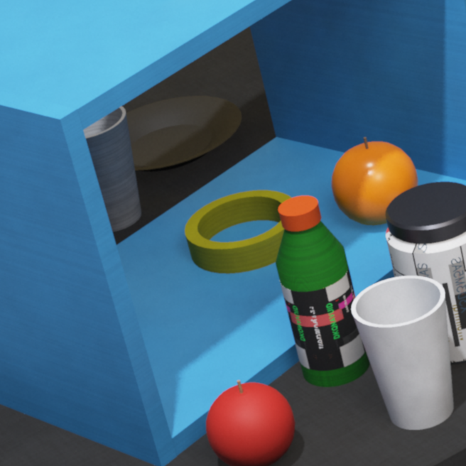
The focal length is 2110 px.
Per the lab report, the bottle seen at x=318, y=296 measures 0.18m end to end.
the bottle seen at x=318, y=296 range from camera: 1.86m
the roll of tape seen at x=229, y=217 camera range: 2.17m
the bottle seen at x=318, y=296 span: 0.18m
